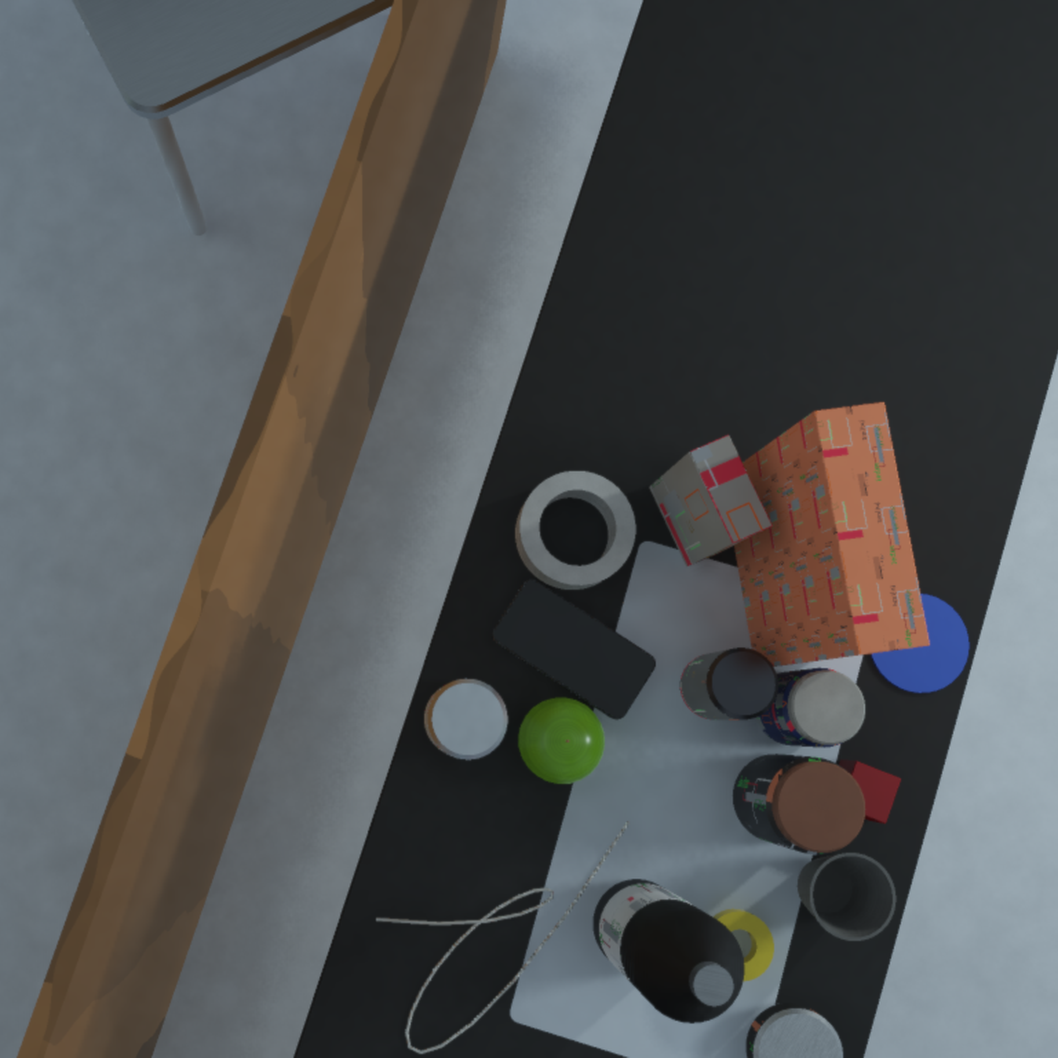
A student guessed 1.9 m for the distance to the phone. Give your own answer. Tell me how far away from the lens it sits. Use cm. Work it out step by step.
True size ~ 7.5 cm
Endpoints: (554, 679), (595, 617)
Size in pixels = sqrt((595 - 554)**2 + (679 - 617)**2) = 74 px
Focal length ~ 1370 px
Distance = focal length * true size / size in pixels = 1370 * 7.5 / 74 = 138.9 cm
